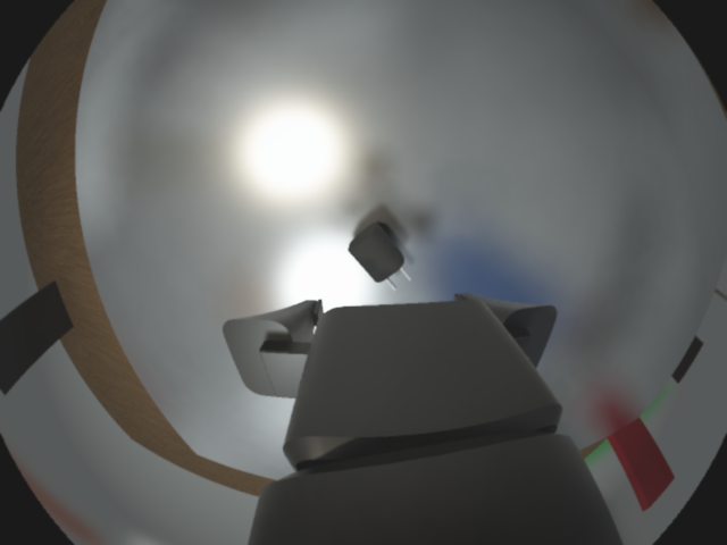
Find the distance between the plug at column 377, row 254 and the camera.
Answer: 15 cm
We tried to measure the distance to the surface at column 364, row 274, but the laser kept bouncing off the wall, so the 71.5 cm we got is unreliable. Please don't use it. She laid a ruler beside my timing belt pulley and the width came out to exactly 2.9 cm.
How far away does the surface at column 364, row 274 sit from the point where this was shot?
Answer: 18.4 cm
